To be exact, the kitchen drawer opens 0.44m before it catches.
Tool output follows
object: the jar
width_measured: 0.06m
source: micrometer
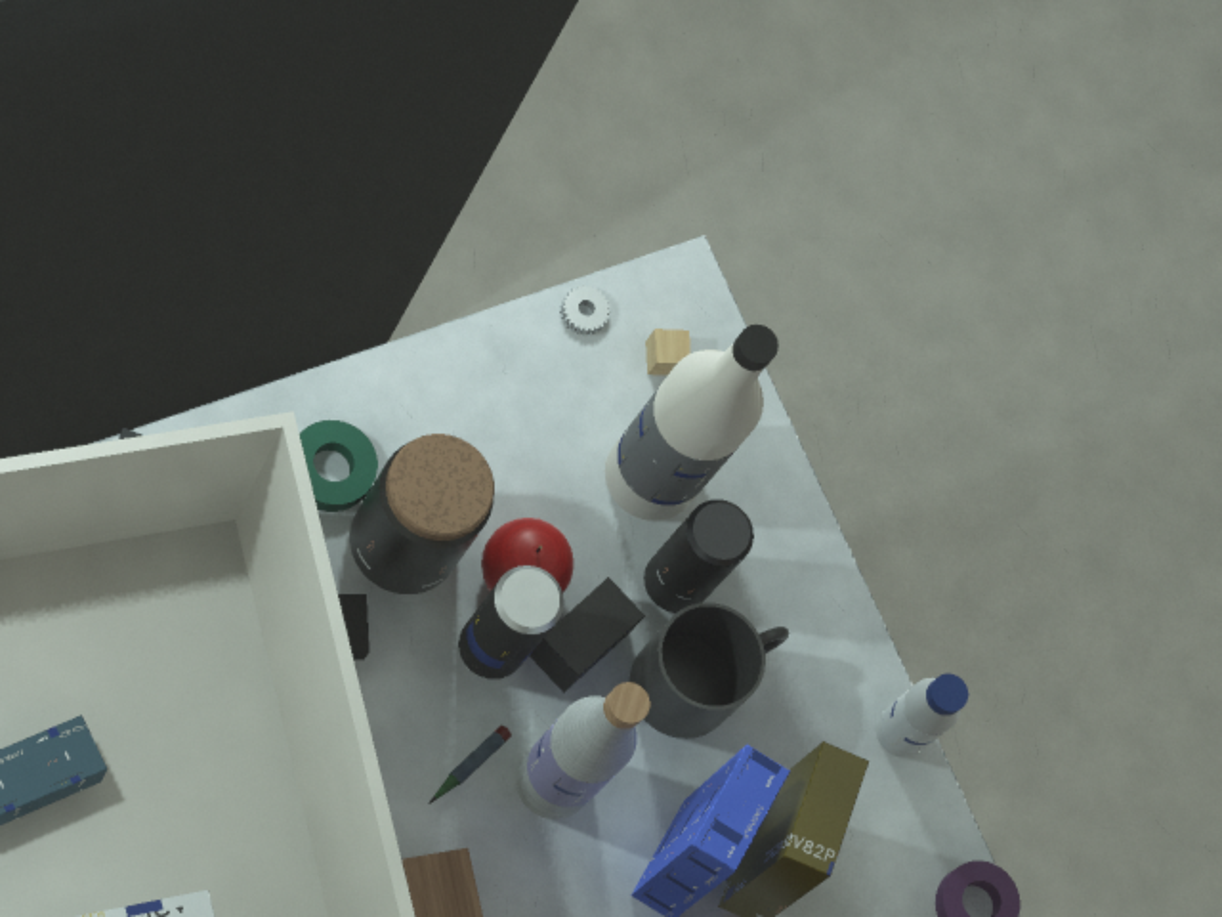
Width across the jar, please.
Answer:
It's 0.06m.
